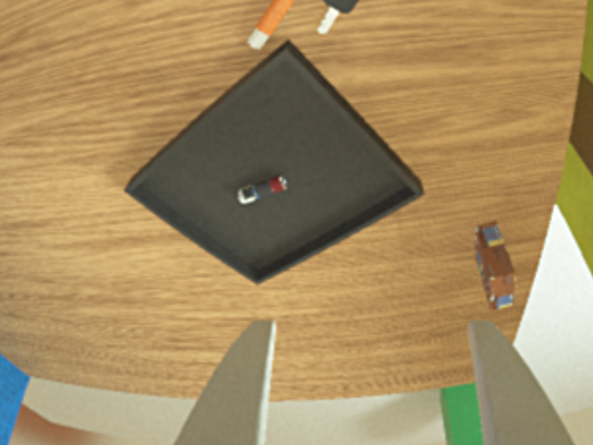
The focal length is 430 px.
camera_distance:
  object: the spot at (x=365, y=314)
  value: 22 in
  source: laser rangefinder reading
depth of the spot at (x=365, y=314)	22 in
